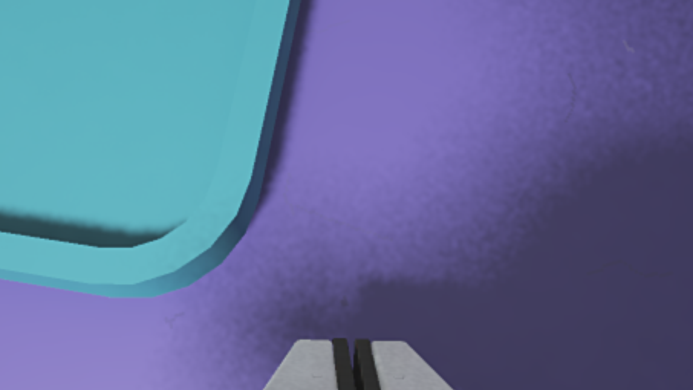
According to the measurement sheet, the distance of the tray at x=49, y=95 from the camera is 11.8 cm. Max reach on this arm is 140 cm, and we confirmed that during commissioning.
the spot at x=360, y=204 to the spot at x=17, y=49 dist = 6.6 cm
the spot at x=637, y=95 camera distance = 11.9 cm
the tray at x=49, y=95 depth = 11.8 cm
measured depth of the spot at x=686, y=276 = 10.9 cm
